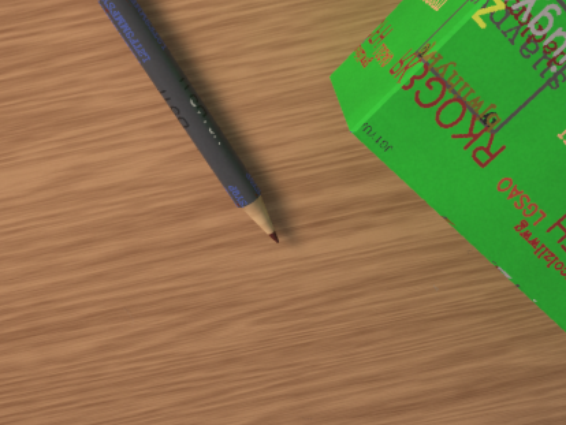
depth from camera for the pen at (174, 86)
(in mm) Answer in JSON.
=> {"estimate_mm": 191}
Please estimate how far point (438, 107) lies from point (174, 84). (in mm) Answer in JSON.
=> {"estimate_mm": 71}
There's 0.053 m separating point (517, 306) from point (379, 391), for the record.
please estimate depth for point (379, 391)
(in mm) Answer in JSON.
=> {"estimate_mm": 242}
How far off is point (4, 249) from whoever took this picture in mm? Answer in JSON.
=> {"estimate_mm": 215}
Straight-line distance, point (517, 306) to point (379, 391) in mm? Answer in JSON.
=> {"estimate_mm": 53}
